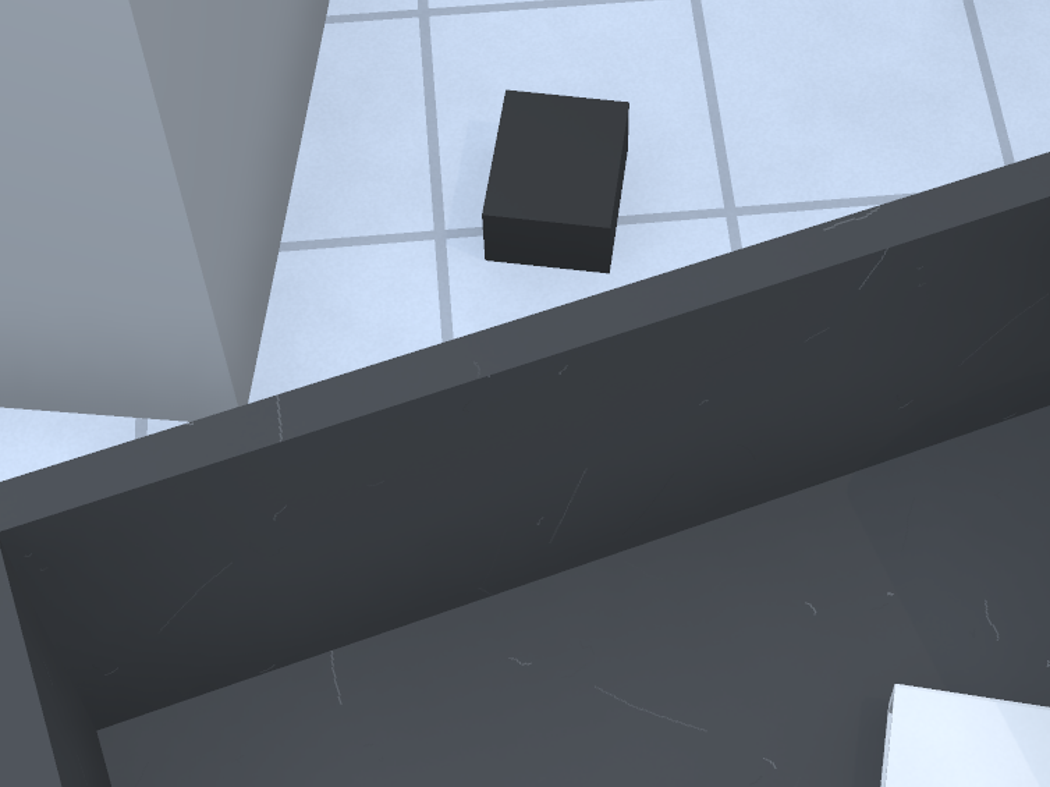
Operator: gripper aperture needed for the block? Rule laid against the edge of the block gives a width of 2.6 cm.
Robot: 2.6 cm
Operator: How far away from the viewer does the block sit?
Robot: 41.1 cm
